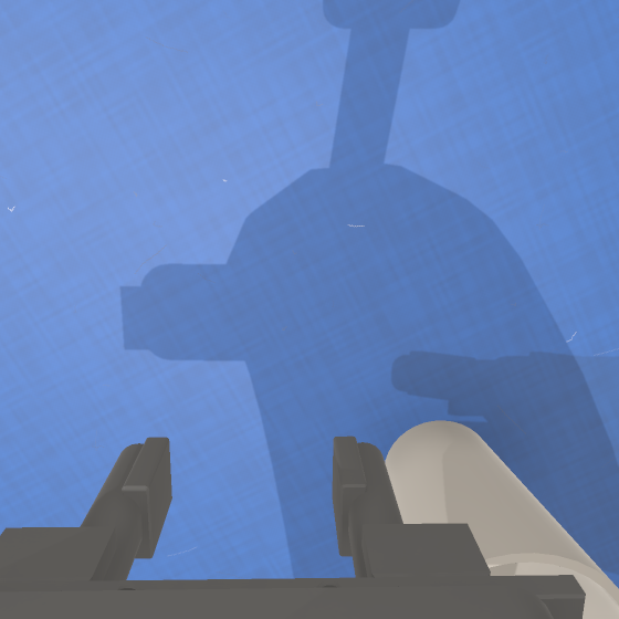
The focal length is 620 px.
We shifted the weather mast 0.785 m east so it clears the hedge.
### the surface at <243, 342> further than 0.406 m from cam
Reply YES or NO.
NO

